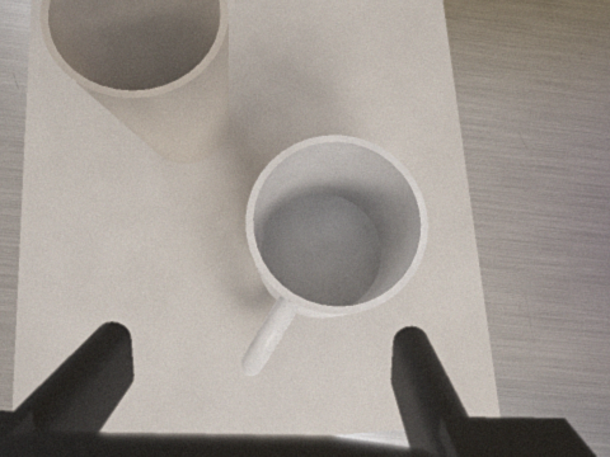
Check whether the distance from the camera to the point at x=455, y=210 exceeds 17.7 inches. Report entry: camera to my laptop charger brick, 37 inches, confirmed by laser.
no
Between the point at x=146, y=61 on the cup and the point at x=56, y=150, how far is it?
3.1 inches
